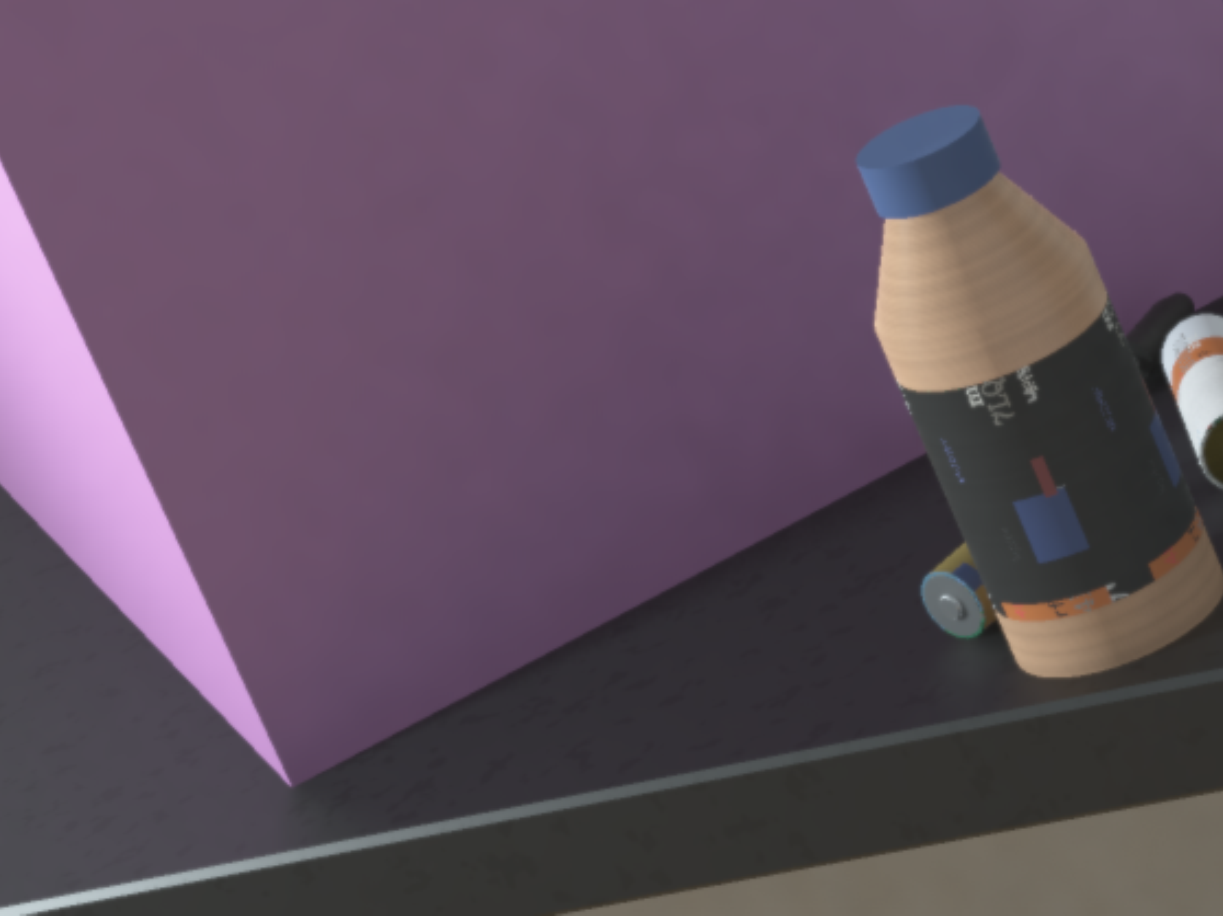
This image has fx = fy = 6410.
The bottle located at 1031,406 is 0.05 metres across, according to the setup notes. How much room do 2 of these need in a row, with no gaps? It works out to 0.1 metres.
